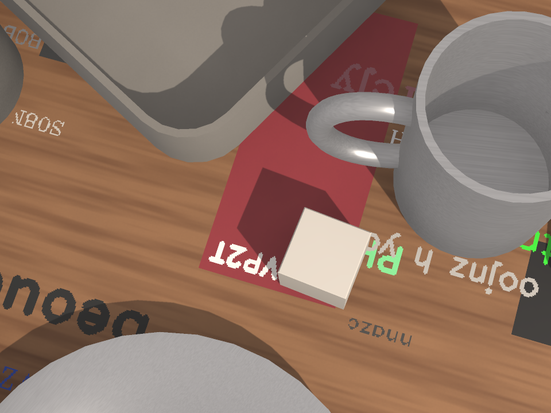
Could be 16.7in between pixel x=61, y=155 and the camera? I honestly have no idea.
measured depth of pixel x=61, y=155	15.1in
